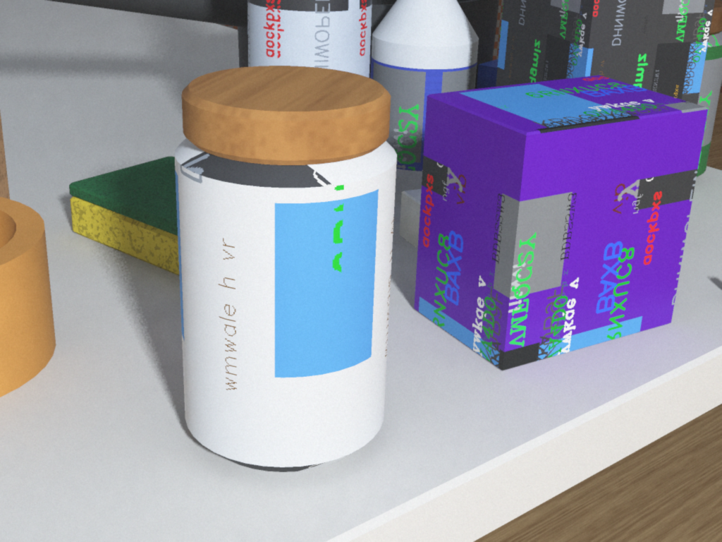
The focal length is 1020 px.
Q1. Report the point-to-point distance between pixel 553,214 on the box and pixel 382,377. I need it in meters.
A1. 0.093 meters

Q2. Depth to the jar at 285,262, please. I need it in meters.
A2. 0.285 meters

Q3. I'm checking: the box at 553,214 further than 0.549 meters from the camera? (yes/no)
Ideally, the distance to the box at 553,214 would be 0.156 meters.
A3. No

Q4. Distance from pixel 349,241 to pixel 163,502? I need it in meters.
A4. 0.097 meters

